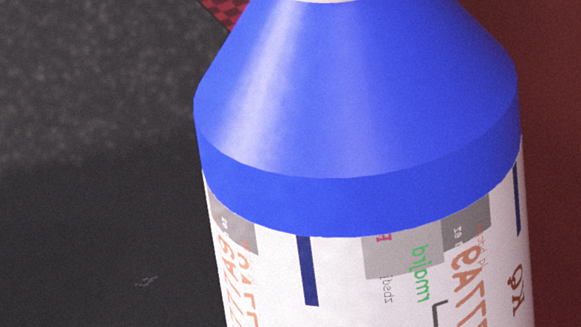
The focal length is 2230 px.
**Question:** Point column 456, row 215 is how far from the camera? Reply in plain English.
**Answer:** Around 16 inches.

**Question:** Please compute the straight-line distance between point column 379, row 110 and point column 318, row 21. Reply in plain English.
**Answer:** Just about 0.8 inches.

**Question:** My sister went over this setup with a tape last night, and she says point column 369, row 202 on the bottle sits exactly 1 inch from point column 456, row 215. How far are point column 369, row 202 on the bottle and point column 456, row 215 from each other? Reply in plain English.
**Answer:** It comes to 1 inch.

